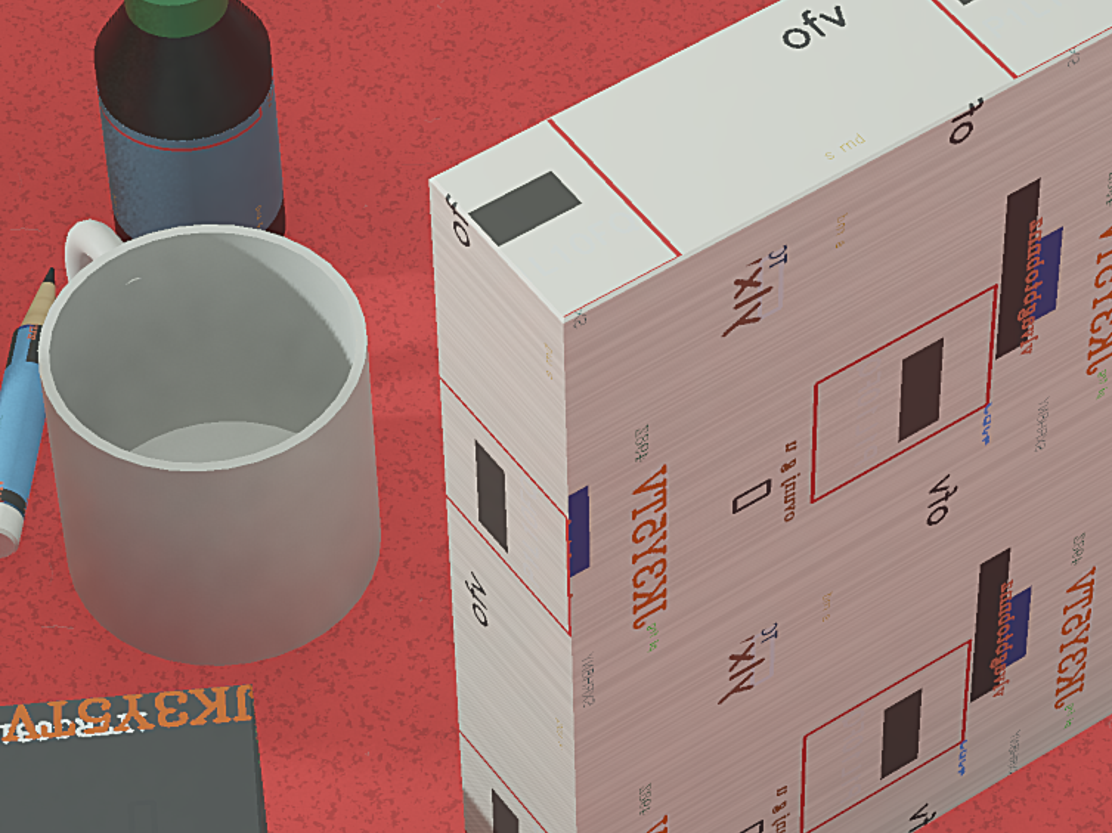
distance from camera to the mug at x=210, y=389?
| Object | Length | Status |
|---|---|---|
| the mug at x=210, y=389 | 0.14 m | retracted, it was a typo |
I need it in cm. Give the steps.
Physical span ≈ 12.4 cm
Edges: (194, 226), (225, 665)
Span in pixels = √((225 − 194)² + (665 − 226)²) = 440 px
Focal length ≈ 5020 px
Distance = focal length × physical span ÷ span in pixels = 5020 × 12.4 ÷ 440 = 141.5 cm
